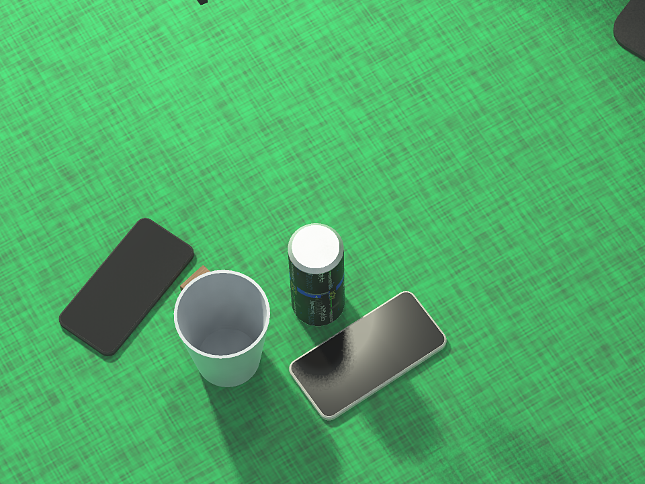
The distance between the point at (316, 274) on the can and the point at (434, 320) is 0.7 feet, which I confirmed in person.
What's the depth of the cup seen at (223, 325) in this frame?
9.1 feet
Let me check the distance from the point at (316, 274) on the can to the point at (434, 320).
0.7 feet
